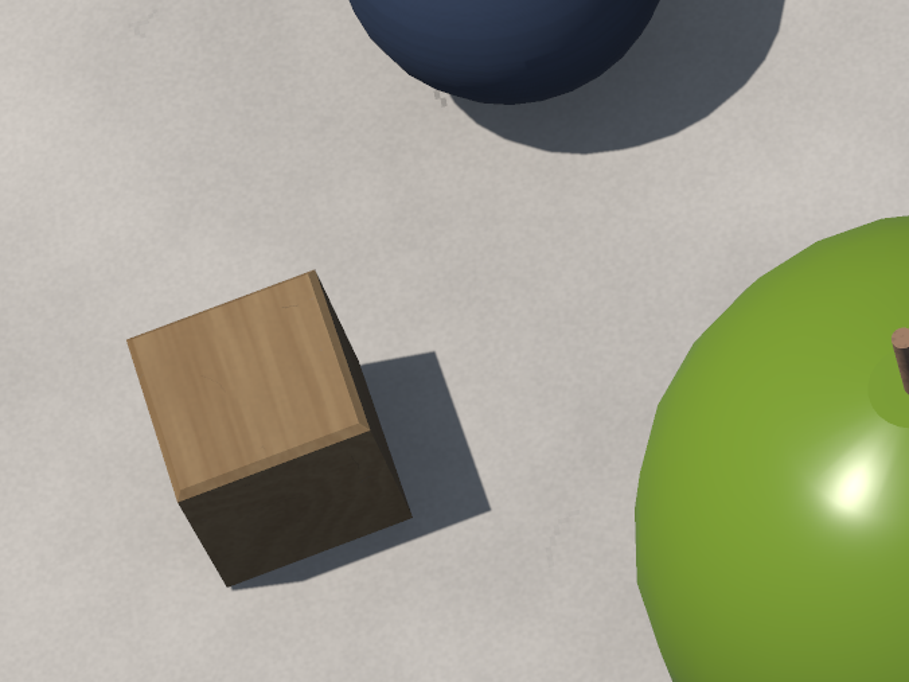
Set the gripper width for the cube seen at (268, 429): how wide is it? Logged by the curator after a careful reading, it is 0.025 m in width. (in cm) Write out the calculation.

Real size ≈ 2.5 cm (from the question)
Answer: 2.5 cm
